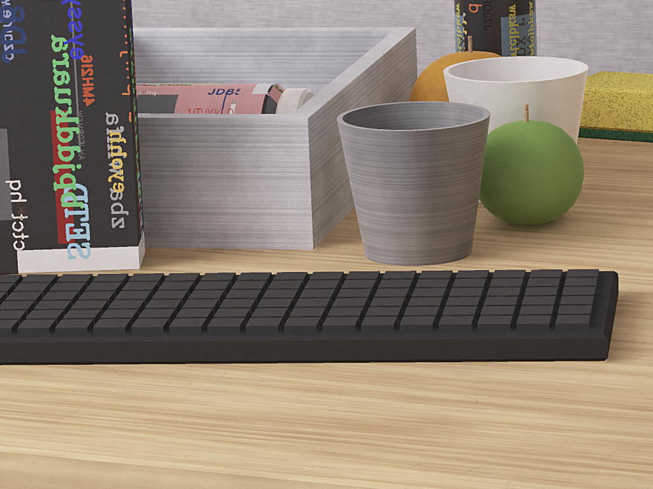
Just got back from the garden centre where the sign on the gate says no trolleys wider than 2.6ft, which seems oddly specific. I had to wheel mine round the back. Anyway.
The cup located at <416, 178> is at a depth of 5.9ft.
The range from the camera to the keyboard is 5.4ft.
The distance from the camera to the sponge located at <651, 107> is 6.9ft.
